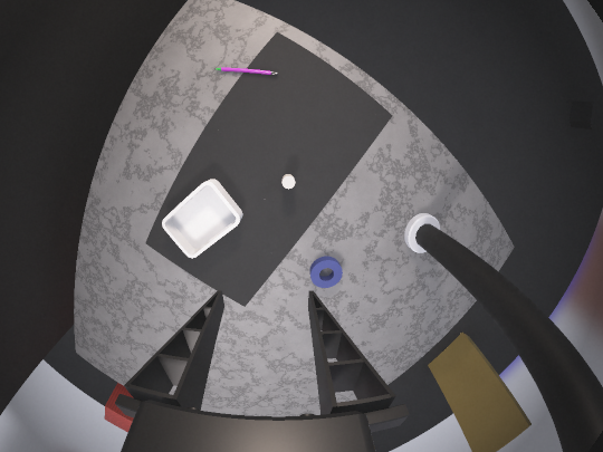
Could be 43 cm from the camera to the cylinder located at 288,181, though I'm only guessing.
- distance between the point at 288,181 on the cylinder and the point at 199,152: 18 cm
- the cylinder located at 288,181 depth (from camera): 41 cm
